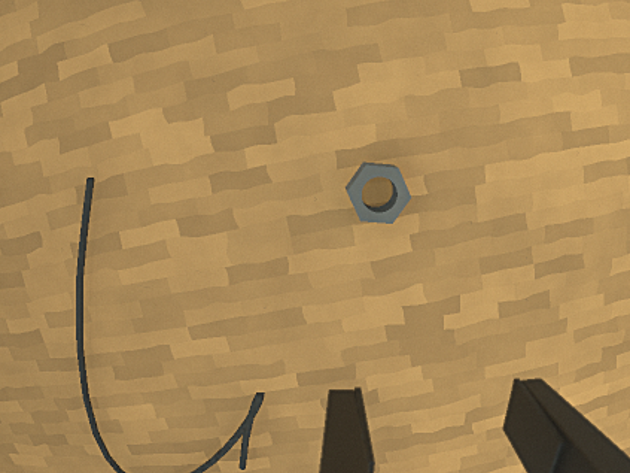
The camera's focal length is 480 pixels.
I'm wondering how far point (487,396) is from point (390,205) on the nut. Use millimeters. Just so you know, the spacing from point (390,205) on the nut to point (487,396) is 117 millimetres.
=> It comes to 117 mm.
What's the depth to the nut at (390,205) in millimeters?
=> The camera is 198 mm from the nut at (390,205).
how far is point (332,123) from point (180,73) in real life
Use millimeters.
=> It comes to 68 mm.
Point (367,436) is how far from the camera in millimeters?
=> That's 57 mm.
